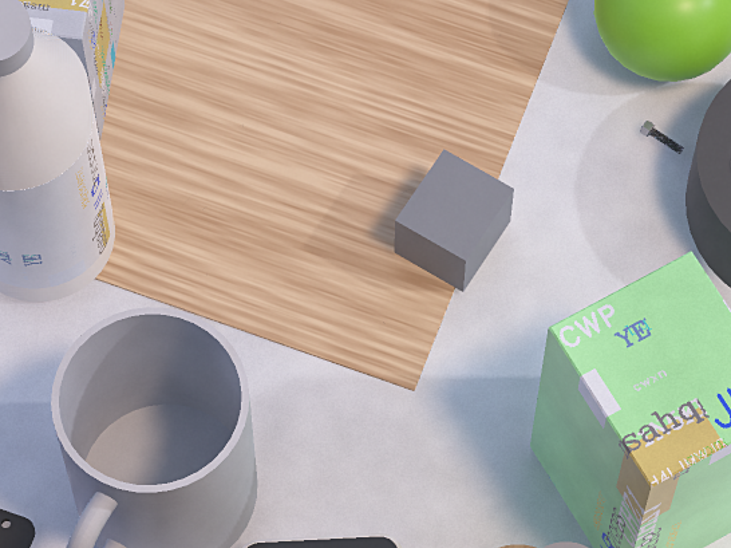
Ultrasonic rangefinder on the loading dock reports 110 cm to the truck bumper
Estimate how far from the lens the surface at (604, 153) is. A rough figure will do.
133 cm
